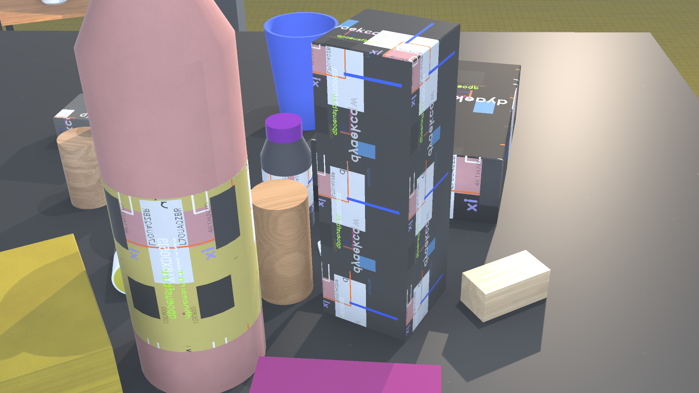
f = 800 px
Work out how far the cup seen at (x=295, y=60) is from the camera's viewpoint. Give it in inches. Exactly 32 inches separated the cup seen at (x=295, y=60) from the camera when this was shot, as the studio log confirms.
32 inches.

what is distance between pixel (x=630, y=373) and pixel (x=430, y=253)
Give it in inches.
About 6.2 inches.

